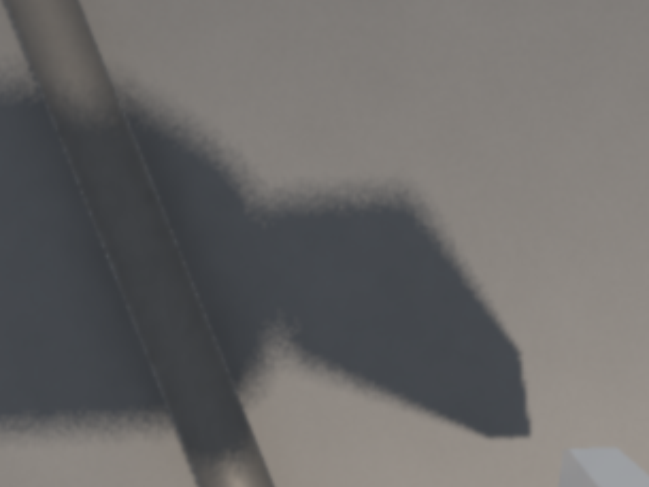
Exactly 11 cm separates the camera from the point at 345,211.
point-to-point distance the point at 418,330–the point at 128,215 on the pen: 3.6 cm.
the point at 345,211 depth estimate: 11 cm.
